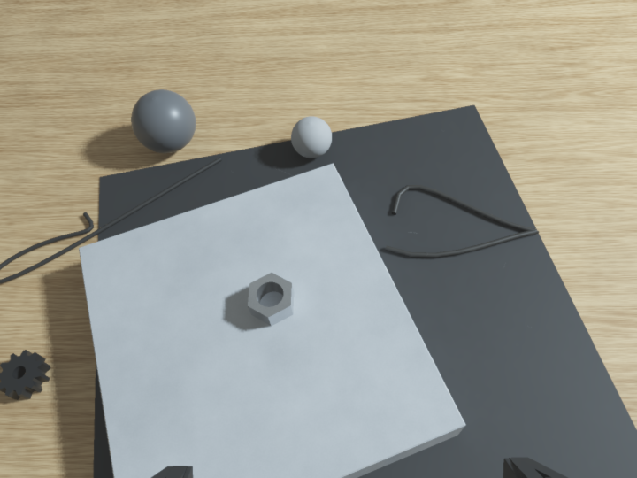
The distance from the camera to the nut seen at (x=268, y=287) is 40 cm.
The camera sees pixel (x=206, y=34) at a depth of 64 cm.
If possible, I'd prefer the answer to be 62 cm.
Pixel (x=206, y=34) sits 64 cm from the camera.
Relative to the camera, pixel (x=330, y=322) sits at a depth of 40 cm.
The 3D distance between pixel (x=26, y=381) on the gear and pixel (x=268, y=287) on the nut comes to 20 cm.
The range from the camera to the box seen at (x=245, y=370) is 38 cm.
